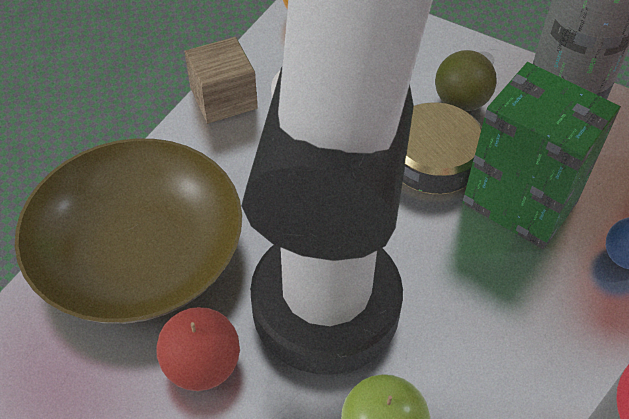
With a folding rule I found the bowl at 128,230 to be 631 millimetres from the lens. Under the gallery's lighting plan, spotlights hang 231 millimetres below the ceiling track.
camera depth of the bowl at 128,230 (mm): 631
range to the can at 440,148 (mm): 646
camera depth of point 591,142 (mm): 542
